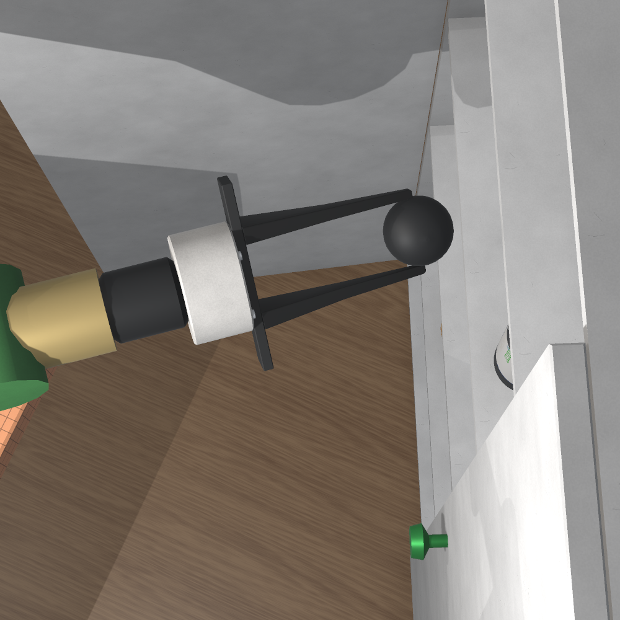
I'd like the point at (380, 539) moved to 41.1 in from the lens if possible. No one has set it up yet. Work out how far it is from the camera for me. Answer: The camera is 61.1 in from the point at (380, 539).
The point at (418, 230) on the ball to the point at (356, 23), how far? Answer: Estimated: 12.7 in.
